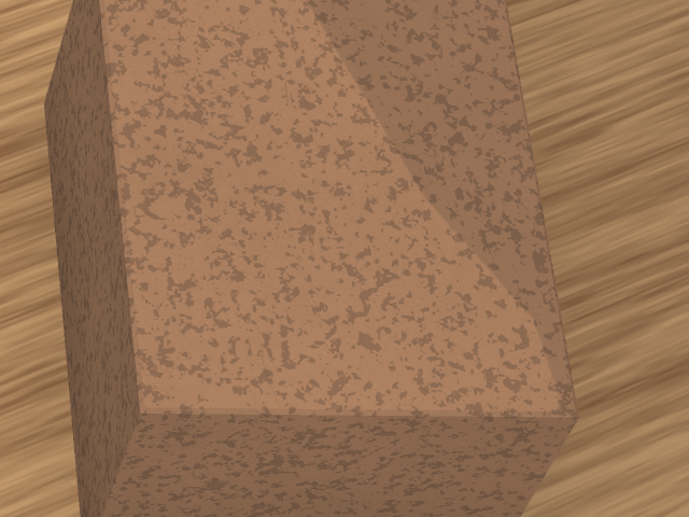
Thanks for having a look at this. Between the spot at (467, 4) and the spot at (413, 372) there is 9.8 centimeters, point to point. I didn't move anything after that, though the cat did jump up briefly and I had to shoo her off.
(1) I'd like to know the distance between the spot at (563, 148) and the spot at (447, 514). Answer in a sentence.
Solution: The 3D distance between the spot at (563, 148) and the spot at (447, 514) comes to 12.7 centimeters.
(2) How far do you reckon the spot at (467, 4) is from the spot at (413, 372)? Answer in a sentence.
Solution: The segment joining the spot at (467, 4) and the spot at (413, 372) has a length of 9.8 centimeters.
